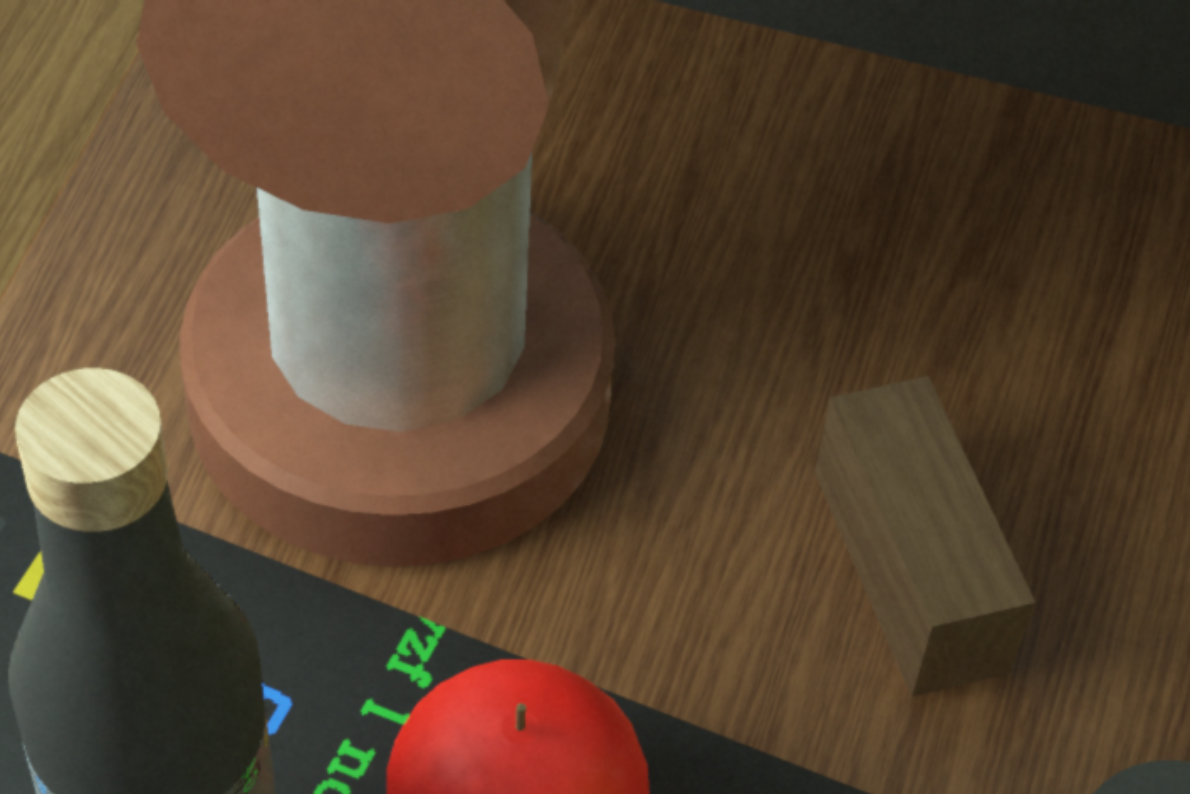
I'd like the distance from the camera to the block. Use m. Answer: 0.758 metres, roughly.
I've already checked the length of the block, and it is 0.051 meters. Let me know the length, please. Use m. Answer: It's 0.051 metres long.
